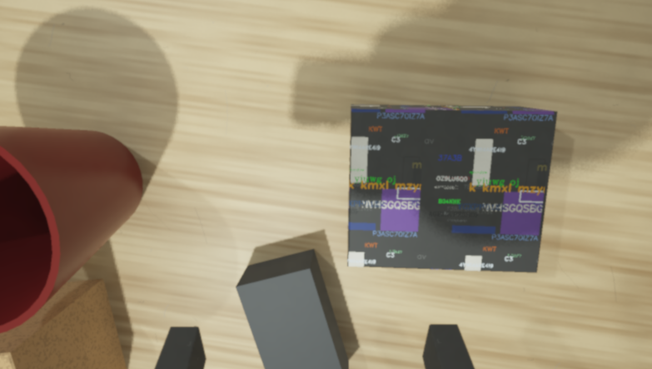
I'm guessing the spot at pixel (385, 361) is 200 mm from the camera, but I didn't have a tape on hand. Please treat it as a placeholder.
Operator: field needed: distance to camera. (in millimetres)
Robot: 271 mm
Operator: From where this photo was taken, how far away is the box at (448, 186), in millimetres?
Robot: 200 mm
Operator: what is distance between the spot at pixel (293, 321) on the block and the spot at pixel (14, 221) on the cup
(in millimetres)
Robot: 155 mm
